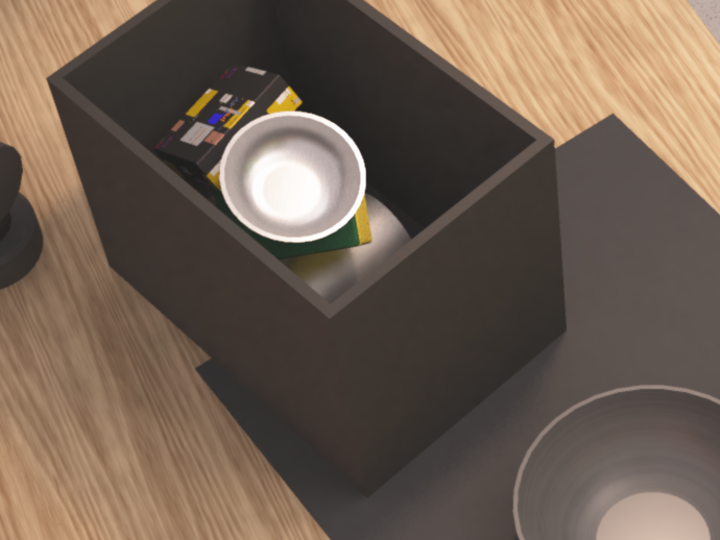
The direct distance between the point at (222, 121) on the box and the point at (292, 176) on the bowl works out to 0.07 m.
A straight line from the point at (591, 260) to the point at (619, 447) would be 0.18 m long.
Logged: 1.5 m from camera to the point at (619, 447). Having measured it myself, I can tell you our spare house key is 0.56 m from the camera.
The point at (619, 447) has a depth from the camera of 1.5 m.
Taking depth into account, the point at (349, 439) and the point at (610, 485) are 0.18 m apart.
